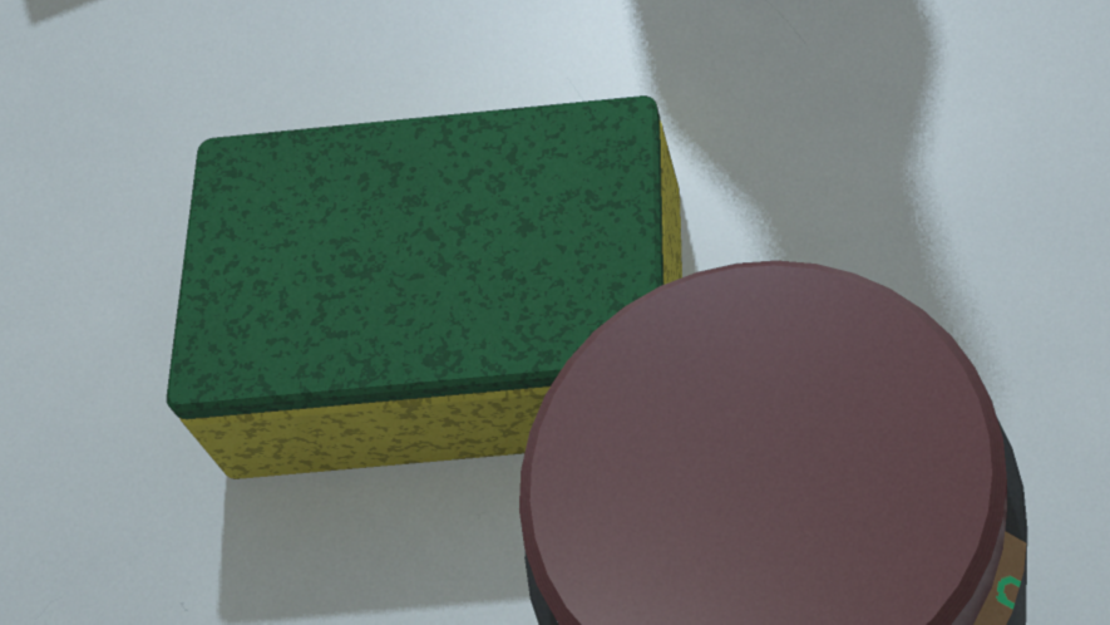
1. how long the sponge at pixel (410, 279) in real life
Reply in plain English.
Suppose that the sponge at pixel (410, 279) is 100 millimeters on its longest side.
The span of the sponge at pixel (410, 279) along its longest direction is 100 millimeters.
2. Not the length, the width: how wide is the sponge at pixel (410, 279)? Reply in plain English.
The sponge at pixel (410, 279) measures 70 millimeters across.
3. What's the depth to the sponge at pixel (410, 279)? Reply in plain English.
The z-distance from the camera to the sponge at pixel (410, 279) is 392 millimeters.
